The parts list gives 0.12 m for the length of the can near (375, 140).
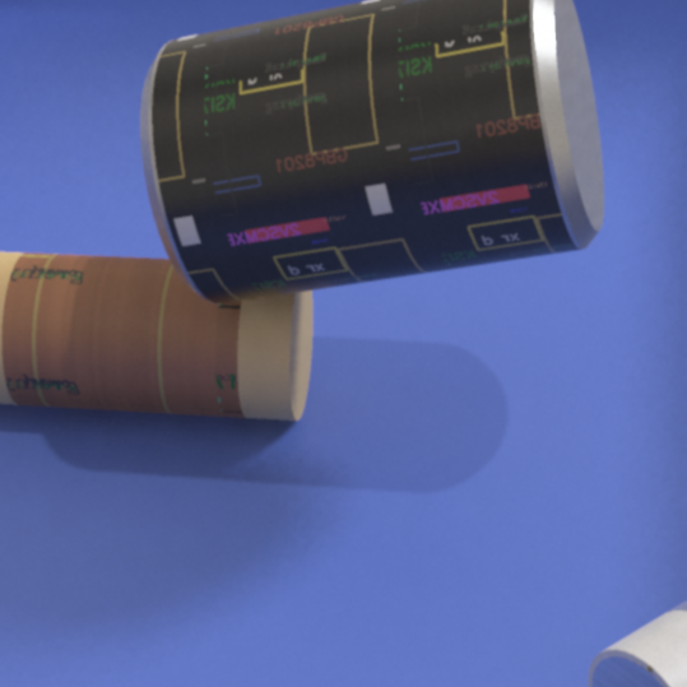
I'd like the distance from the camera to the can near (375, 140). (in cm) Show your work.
Actual size = 12.0 cm (as stated)
Edges: (146, 177), (594, 102)
Size in pixels = √((594 - 146)² + (177 - 102)²) = 454 px
Focal length ≈ 1960 px
Depth = focal length × actual size / size in pixels = 1960 × 12.0 / 454 = 51.8 cm
